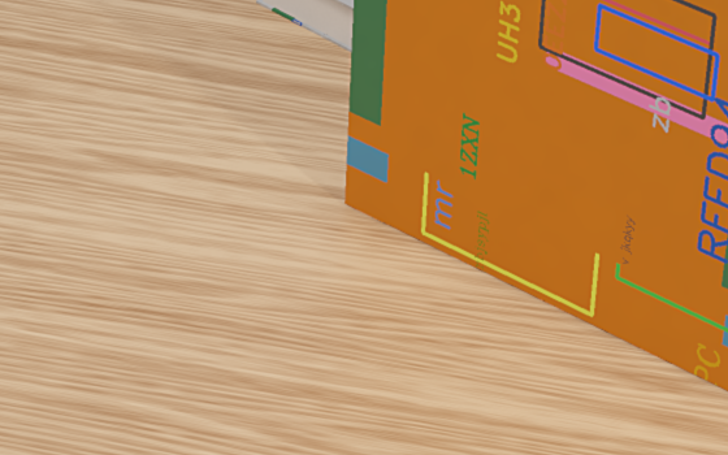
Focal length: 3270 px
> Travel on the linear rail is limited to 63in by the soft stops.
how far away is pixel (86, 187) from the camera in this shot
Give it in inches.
Around 43in.
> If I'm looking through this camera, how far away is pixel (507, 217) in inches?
Around 40.9in.
